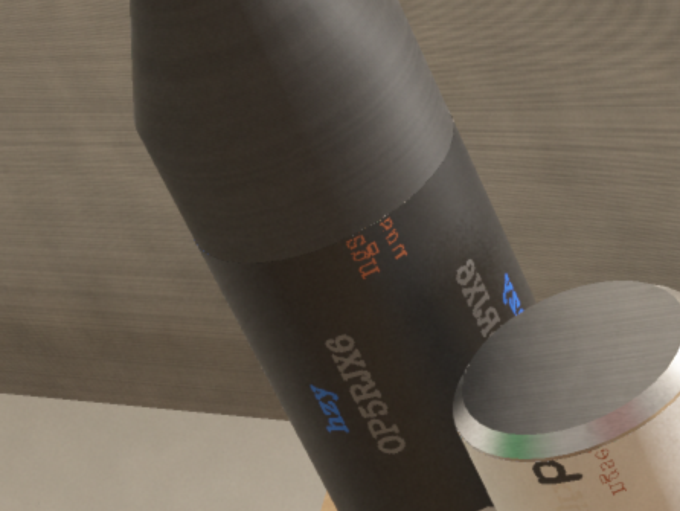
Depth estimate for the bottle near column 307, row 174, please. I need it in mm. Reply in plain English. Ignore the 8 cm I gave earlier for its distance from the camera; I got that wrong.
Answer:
The depth is 672 millimeters.
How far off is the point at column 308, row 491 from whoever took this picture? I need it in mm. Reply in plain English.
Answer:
The point at column 308, row 491 sits about 1499 millimeters away.
